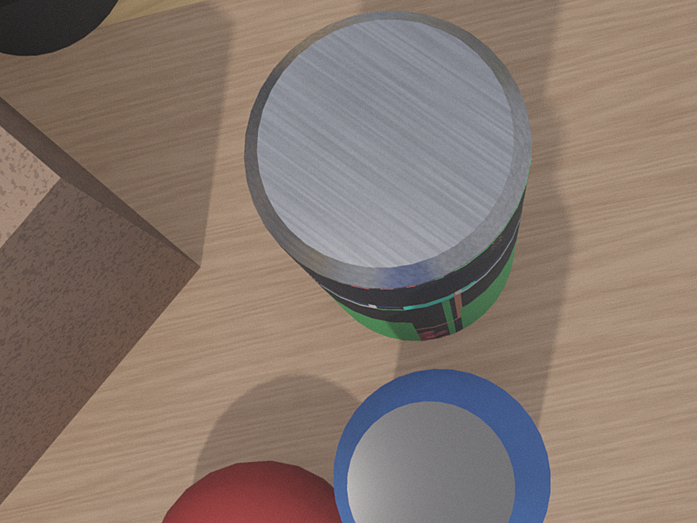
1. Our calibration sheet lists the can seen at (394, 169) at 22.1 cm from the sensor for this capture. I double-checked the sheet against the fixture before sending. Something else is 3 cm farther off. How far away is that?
25.1 cm
